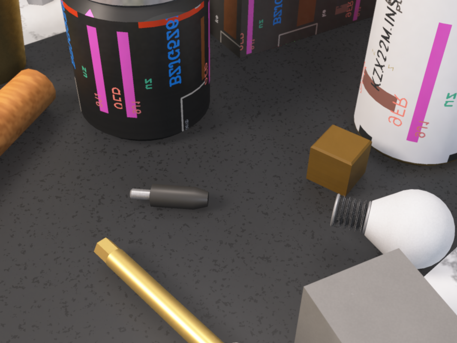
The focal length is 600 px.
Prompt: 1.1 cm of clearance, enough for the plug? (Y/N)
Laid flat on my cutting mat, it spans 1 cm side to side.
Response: Y

